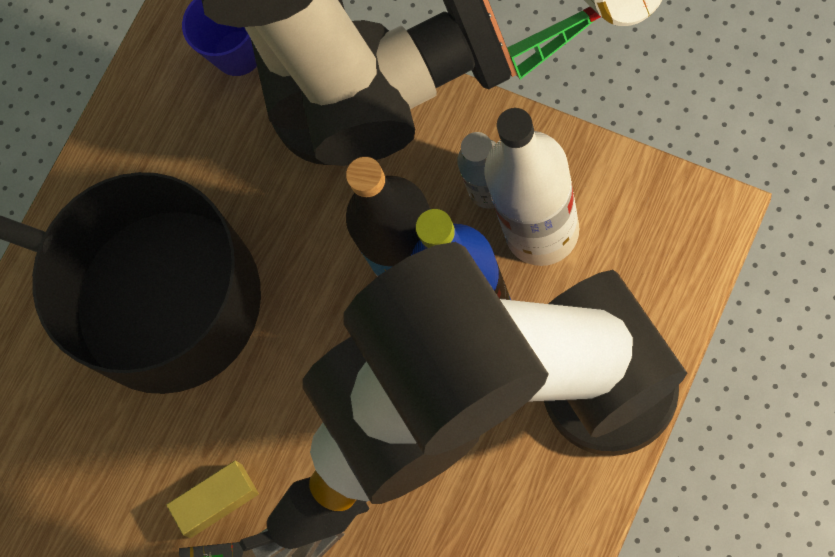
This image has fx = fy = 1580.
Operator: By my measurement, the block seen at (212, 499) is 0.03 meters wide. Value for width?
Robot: For the block seen at (212, 499), the width is 0.03 meters.
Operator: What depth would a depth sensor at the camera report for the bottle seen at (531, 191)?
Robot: Seen from the camera, the bottle seen at (531, 191) lies at a depth of 1.05 meters.
